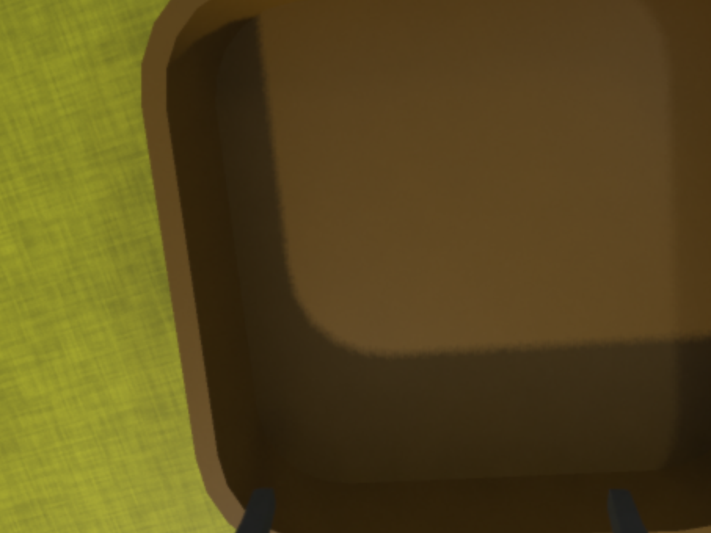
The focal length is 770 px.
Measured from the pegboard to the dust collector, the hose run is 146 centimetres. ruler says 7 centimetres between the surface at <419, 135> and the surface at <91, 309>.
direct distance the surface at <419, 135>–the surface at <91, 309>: 7 centimetres
